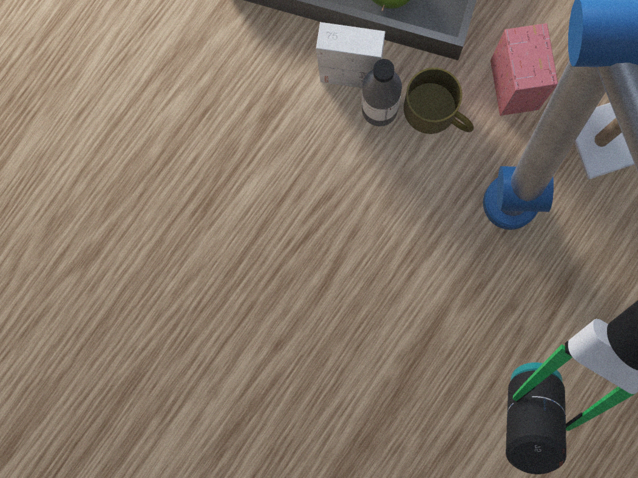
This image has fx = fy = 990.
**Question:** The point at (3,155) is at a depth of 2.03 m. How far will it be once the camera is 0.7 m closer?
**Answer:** Going by the figure you gave, it's 1.33 m.

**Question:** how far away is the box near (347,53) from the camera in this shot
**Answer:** The depth is 1.8 m.

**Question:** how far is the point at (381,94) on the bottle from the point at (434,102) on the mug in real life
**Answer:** I get 0.23 m.

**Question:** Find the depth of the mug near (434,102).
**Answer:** Depth: 2.01 m.

